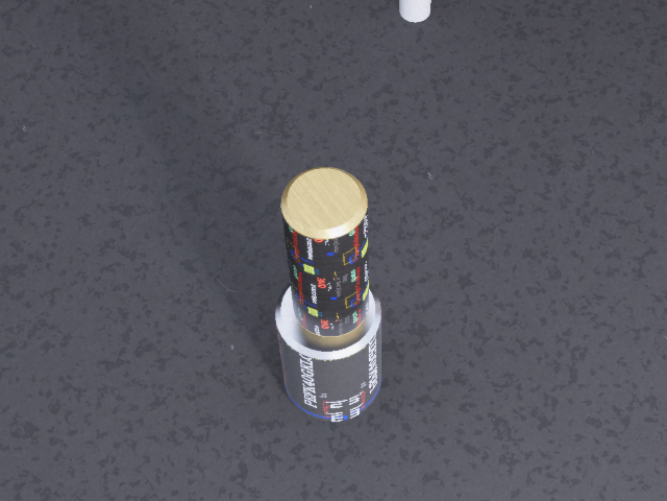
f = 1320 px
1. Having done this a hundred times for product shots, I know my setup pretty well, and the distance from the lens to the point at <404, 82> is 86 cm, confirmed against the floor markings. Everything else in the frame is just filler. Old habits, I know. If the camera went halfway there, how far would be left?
43 cm
